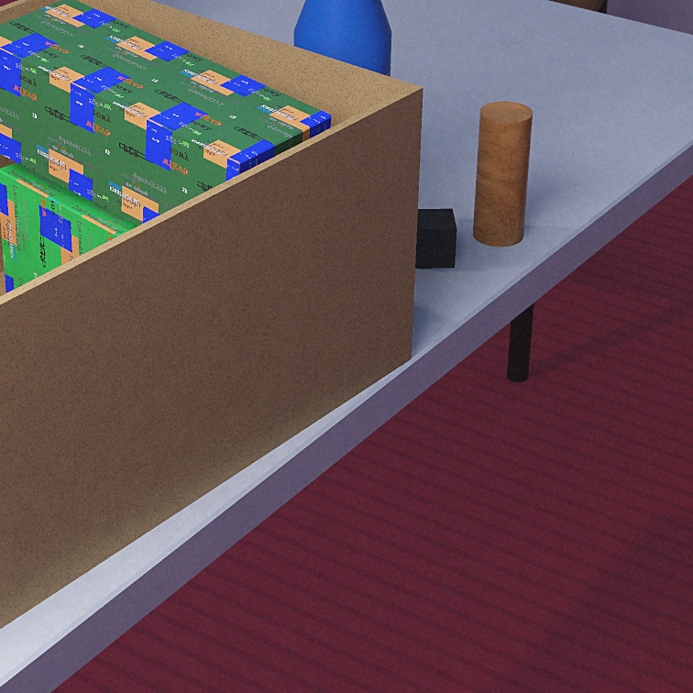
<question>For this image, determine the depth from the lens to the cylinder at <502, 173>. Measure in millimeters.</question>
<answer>The cylinder at <502, 173> sits 1255 millimetres from the camera.</answer>
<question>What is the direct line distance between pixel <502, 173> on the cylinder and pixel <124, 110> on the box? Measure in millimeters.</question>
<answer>Going straight from pixel <502, 173> on the cylinder to pixel <124, 110> on the box covers 297 millimetres.</answer>
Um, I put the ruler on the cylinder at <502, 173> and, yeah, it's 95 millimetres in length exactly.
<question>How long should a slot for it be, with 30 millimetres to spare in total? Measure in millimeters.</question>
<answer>Going by the figure you gave, it's 125 millimetres.</answer>
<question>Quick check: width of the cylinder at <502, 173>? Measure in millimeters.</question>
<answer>The physical width of the cylinder at <502, 173> comes out to 32 millimetres.</answer>
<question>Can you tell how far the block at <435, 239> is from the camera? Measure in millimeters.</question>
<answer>In camera coordinates, the block at <435, 239> has a depth of 1286 millimetres.</answer>
